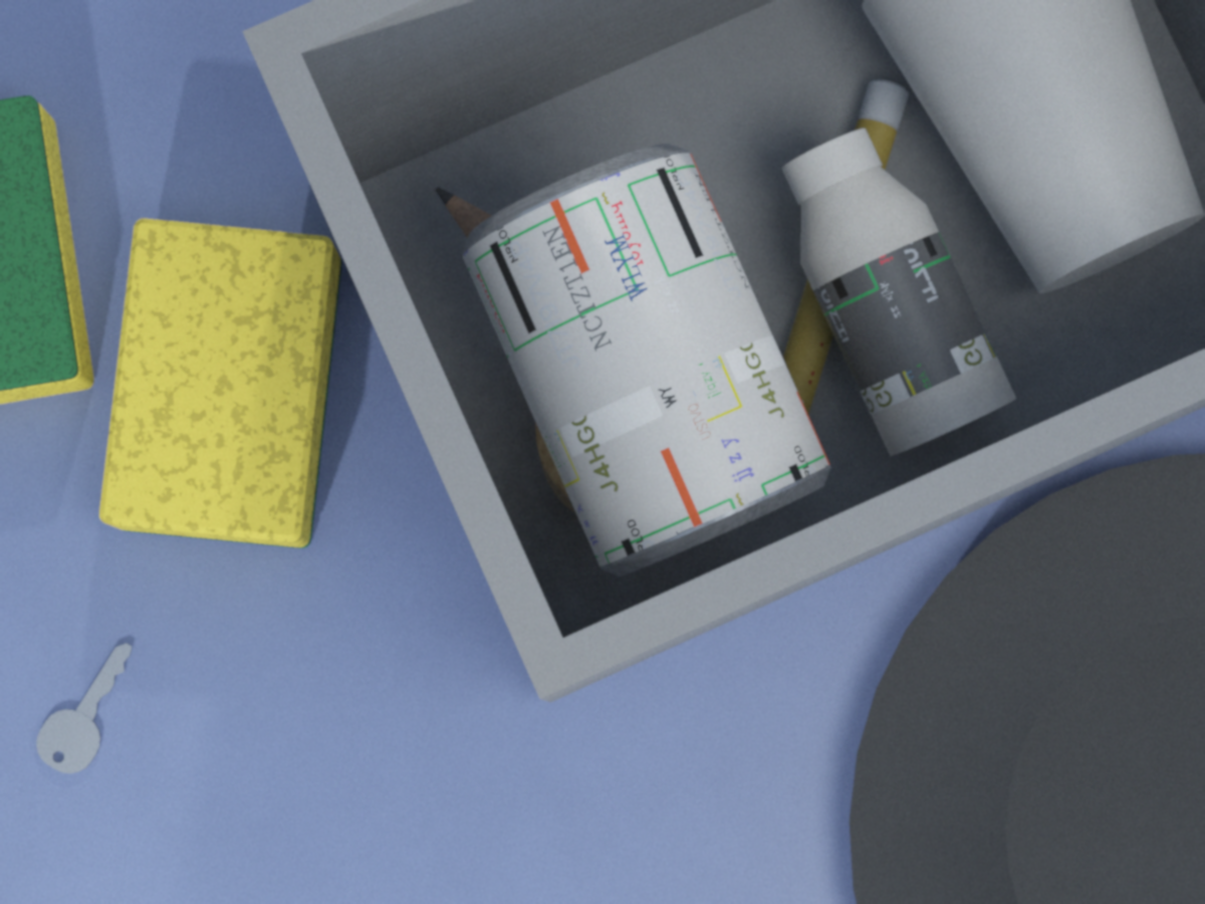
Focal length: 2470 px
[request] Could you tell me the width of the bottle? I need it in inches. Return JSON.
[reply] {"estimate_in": 1.7}
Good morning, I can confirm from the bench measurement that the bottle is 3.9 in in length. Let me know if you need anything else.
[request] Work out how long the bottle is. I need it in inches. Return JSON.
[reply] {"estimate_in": 3.9}
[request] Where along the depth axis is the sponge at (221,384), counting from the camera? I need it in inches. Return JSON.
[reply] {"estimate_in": 31.3}
